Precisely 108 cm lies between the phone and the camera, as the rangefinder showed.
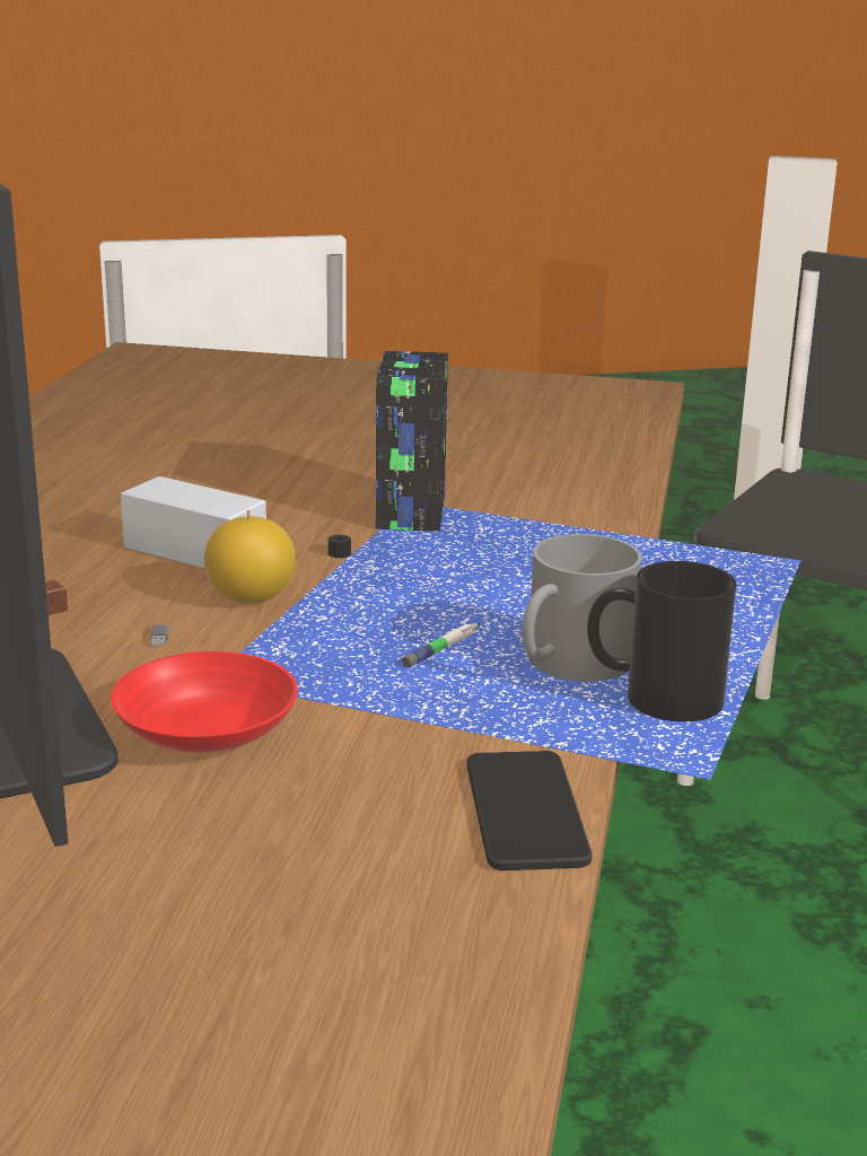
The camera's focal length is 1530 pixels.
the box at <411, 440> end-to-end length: 19 cm
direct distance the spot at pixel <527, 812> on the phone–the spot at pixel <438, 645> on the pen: 27 cm
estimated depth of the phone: 108 cm
